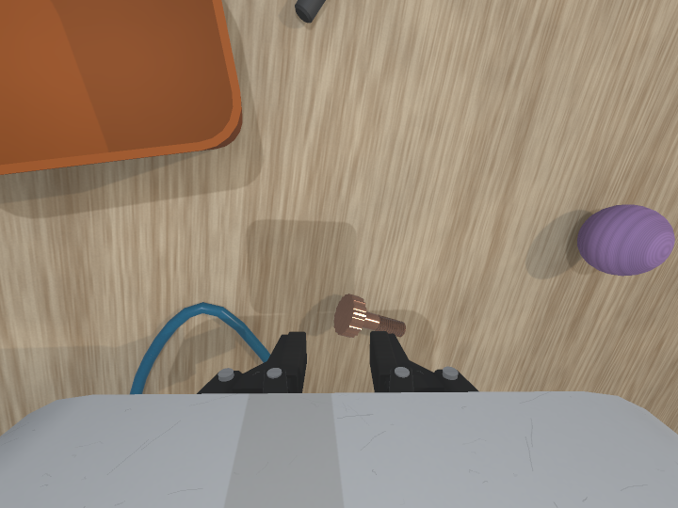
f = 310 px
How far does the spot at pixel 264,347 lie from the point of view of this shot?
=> 0.178 m
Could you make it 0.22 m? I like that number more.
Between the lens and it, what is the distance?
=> 0.178 m
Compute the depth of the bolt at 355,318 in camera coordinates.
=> 0.166 m
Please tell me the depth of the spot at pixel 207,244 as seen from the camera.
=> 0.154 m
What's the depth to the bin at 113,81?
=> 0.121 m
